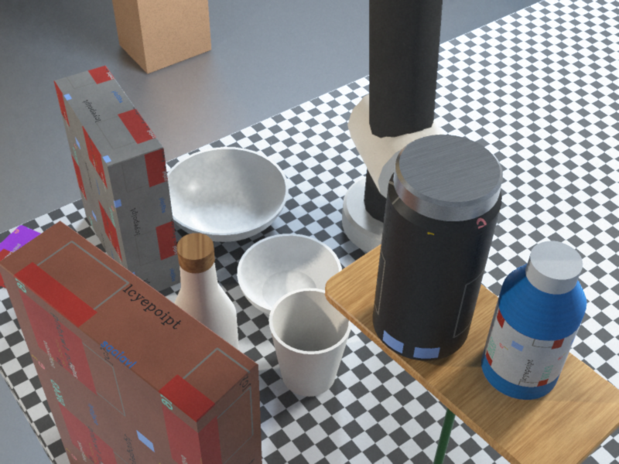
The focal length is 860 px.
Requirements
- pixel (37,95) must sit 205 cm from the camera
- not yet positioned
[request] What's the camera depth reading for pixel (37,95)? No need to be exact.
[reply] About 221 cm.
